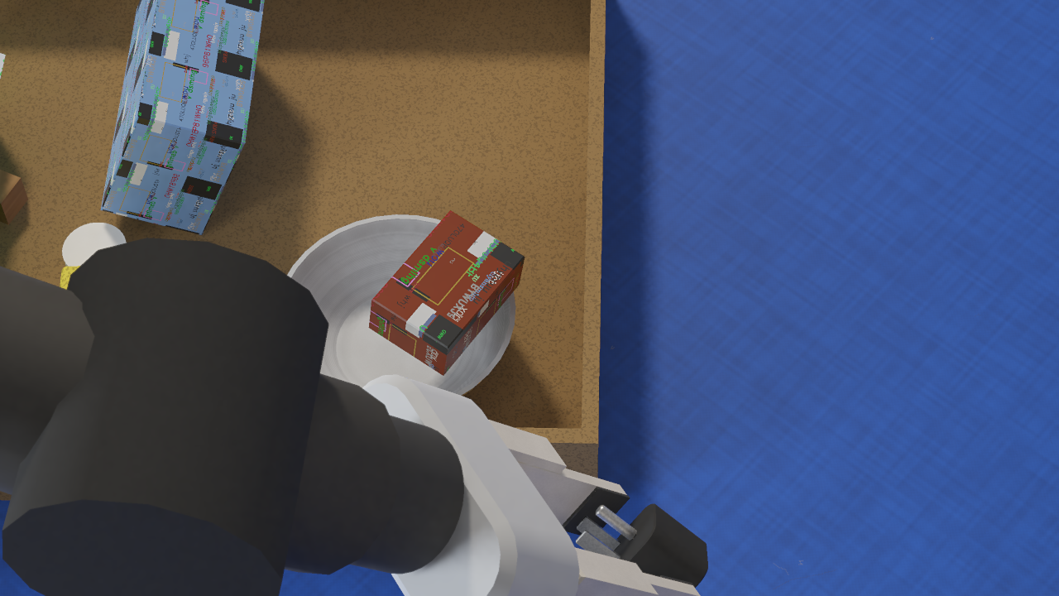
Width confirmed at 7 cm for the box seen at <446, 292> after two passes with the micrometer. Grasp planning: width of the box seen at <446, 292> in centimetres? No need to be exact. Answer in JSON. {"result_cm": 7}
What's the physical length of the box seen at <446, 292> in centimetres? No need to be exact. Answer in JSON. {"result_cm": 10}
